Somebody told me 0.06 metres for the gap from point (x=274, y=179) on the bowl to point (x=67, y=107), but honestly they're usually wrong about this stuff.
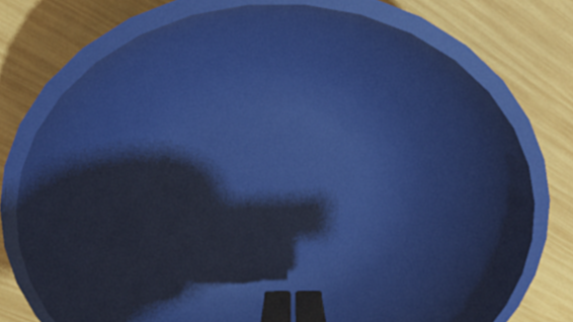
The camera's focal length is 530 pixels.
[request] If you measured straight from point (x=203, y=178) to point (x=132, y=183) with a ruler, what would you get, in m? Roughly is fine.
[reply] 0.02 metres or so.
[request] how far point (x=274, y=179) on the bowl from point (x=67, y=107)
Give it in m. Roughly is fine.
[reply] Somewhere around 0.05 metres.
